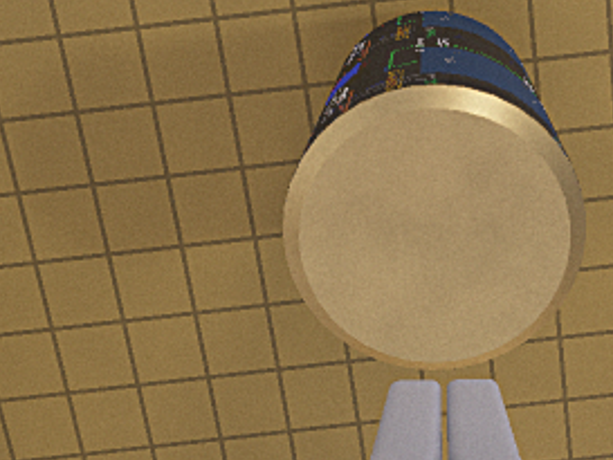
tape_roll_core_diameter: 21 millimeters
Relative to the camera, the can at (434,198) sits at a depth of 203 millimeters.
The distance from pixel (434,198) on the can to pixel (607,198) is 142 millimeters.
